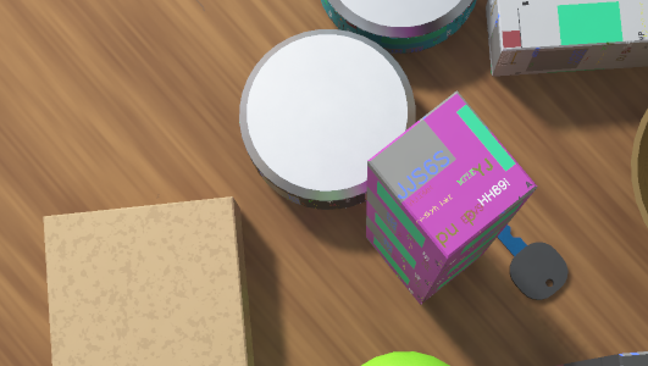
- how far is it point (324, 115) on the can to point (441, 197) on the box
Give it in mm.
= 176
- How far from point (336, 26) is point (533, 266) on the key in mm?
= 157
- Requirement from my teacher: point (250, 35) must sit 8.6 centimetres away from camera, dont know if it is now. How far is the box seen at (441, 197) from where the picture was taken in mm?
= 395
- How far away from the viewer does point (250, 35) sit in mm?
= 607
